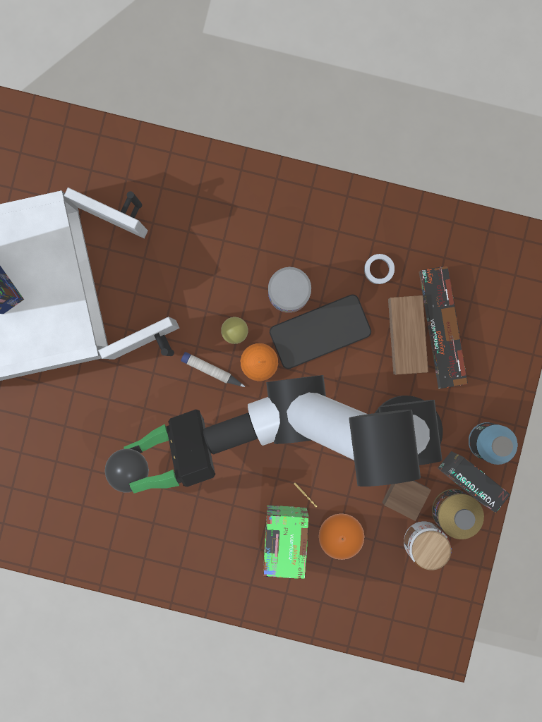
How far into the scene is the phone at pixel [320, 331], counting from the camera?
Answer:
2.5 m.
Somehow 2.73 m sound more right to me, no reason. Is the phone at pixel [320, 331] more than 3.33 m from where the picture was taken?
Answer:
No.
